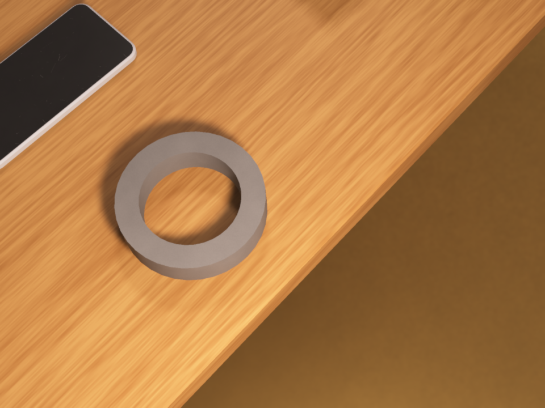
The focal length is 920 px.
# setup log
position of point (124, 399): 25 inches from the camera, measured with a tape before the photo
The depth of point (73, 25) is 30 inches.
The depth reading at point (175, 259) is 26 inches.
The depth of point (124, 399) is 25 inches.
